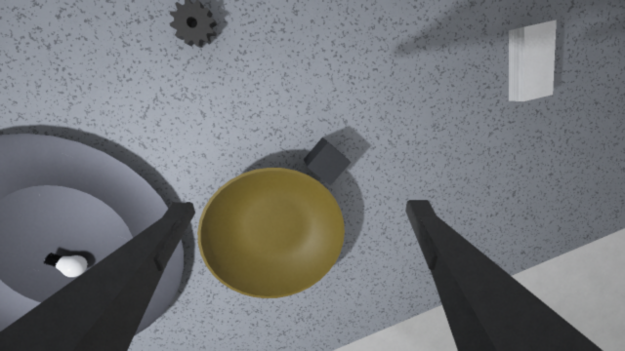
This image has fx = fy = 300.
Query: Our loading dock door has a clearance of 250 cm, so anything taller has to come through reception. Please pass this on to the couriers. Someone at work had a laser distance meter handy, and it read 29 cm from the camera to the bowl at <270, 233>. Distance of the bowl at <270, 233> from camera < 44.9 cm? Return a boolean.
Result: True
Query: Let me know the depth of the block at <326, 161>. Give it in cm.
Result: 25.2
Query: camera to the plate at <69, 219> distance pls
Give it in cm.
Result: 25.9
